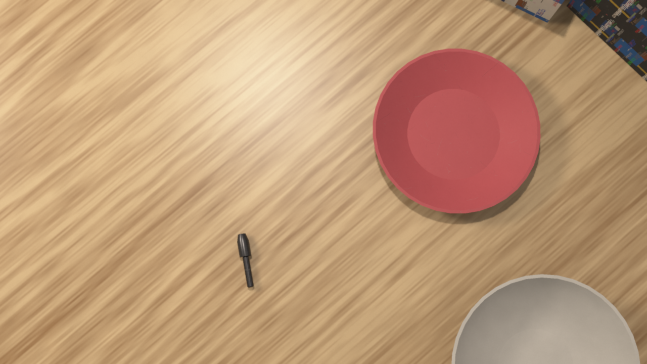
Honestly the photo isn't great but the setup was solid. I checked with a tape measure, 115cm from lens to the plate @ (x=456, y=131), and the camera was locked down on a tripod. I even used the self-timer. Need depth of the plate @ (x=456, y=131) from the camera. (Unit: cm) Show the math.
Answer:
Depth: about 115.0 cm, as given
So the depth is 115.0 cm.
